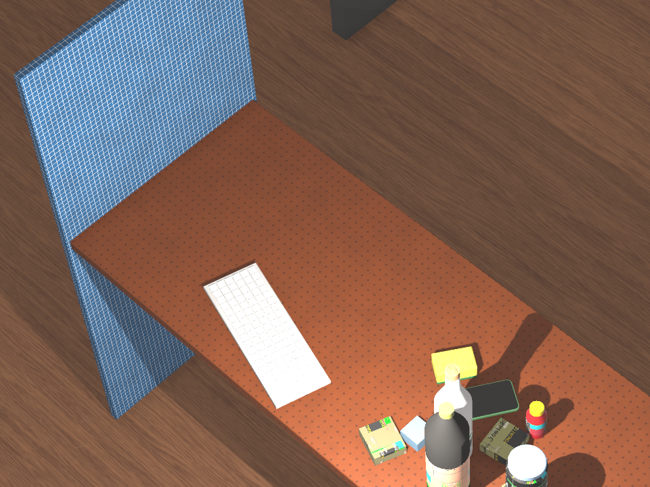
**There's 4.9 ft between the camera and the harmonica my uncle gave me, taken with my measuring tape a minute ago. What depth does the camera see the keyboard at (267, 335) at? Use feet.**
~13.9 ft.

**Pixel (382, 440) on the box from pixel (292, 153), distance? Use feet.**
~2.7 ft.

